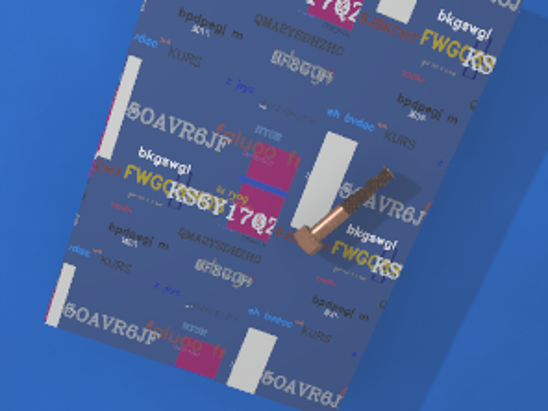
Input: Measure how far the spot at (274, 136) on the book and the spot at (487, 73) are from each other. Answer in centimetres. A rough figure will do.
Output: 8 centimetres.
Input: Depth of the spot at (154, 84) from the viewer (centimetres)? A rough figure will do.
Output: 22 centimetres.
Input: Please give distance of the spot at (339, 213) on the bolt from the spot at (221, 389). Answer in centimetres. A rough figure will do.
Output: 10 centimetres.
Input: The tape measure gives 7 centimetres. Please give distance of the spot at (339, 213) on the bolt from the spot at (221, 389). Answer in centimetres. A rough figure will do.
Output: 7 centimetres.
